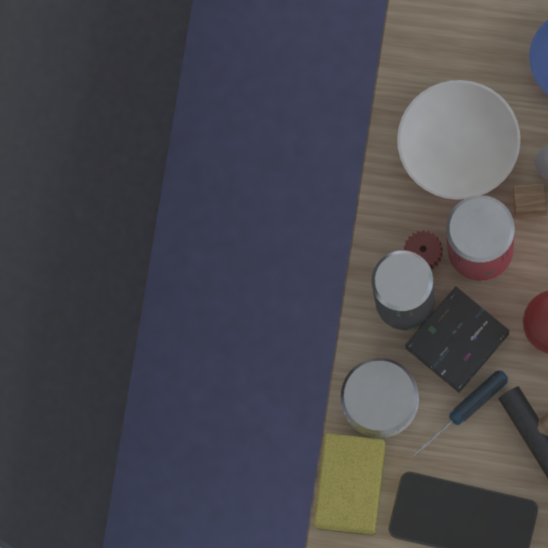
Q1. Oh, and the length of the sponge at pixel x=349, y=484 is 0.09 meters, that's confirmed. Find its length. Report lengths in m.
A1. 0.09 meters

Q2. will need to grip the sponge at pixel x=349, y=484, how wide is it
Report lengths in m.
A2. 0.06 meters

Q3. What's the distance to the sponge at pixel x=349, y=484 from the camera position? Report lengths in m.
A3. 2.68 meters

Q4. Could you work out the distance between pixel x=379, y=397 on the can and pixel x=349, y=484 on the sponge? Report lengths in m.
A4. 0.09 meters

